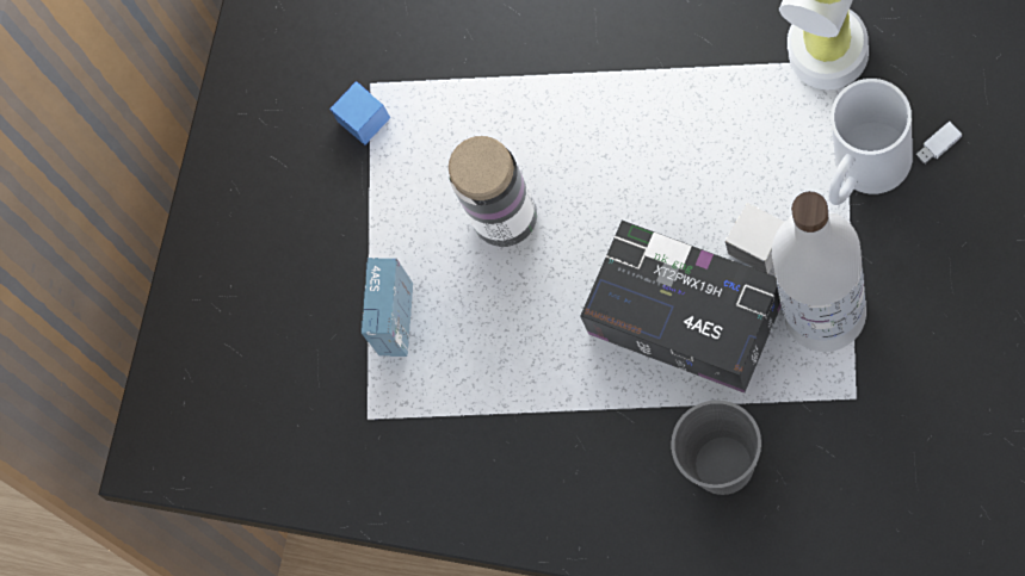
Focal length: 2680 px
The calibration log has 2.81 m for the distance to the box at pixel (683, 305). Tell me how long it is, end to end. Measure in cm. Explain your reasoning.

Distance from the camera = 281.0 cm (as stated)
Edge pixels: (598, 274), (768, 338)
Apparent size = sqrt((768 - 598)**2 + (338 - 274)**2) = 182 px
Actual size = distance from the camera * apparent size / focal length = 281.0 * 182 / 2680 = 19.1 cm
